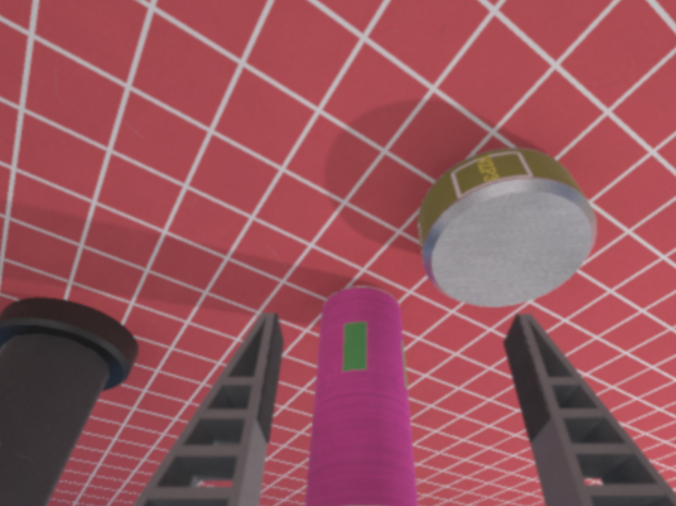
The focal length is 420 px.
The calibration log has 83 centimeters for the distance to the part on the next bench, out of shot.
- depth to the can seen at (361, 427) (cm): 19.9
